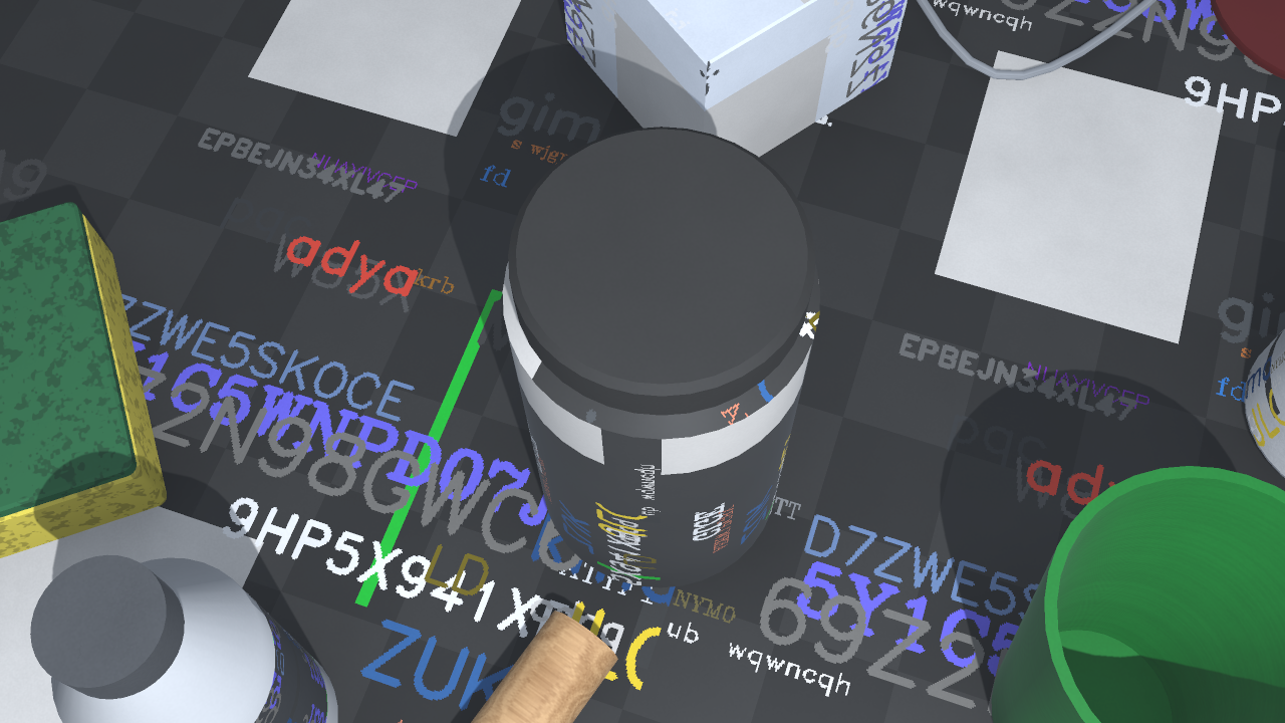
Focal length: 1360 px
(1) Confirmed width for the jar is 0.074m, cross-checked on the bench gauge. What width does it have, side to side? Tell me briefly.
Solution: 0.074m wide.
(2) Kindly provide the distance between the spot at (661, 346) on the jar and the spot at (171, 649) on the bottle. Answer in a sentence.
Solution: I get 0.131m.
